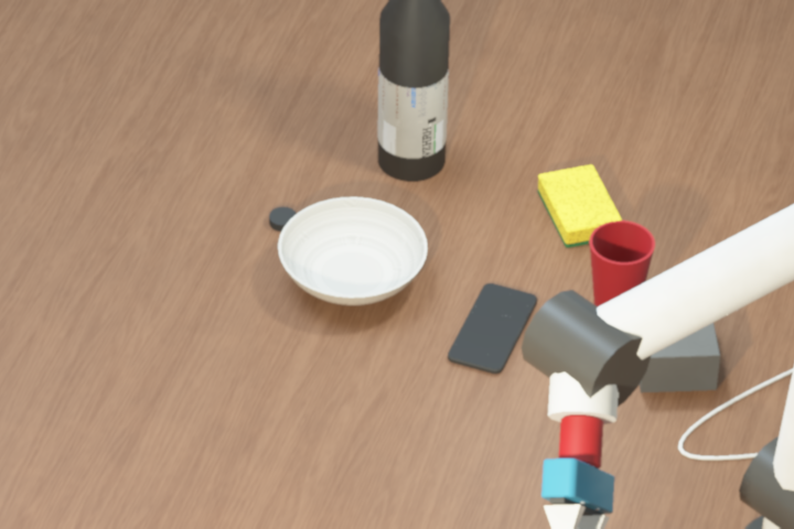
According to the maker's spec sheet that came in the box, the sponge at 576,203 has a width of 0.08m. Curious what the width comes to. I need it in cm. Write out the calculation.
Real span ≈ 8.0 cm (from the question)
There's nothing to calculate: the width is 8.0 cm.
